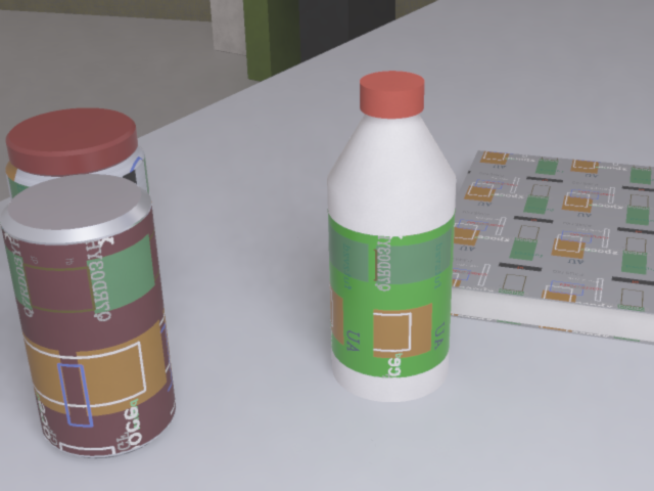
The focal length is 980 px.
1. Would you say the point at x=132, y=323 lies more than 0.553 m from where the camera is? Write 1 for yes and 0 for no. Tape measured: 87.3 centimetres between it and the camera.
1
